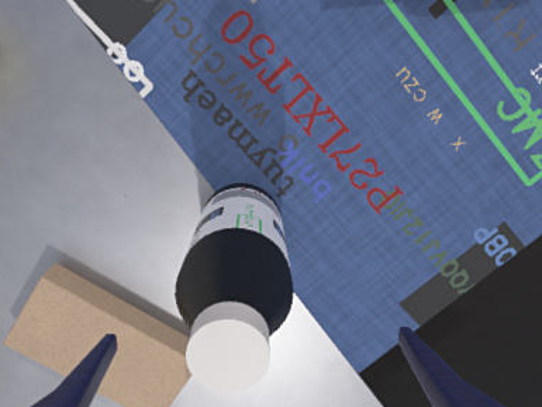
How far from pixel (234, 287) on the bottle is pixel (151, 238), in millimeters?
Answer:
152 mm.
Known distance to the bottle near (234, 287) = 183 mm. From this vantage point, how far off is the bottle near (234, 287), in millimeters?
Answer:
183 mm.
